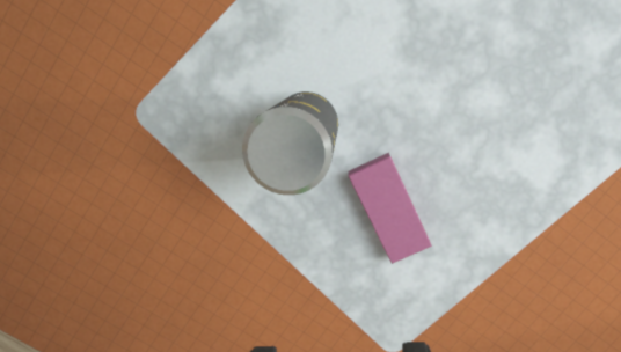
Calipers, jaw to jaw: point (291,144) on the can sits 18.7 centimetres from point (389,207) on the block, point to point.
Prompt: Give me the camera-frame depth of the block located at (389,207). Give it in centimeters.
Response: 50.5

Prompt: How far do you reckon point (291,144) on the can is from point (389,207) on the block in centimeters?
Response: 18.7

